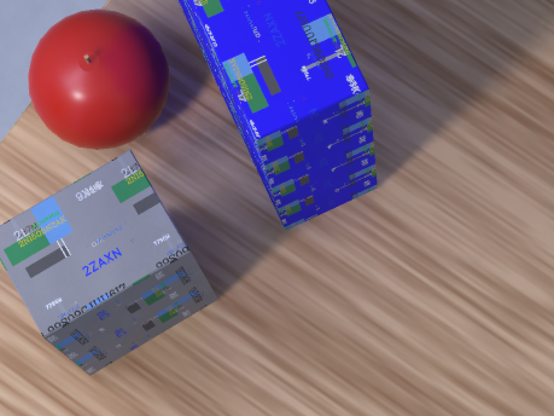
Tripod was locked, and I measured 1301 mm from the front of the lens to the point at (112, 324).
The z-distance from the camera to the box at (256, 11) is 1173 mm.
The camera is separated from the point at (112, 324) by 1301 mm.
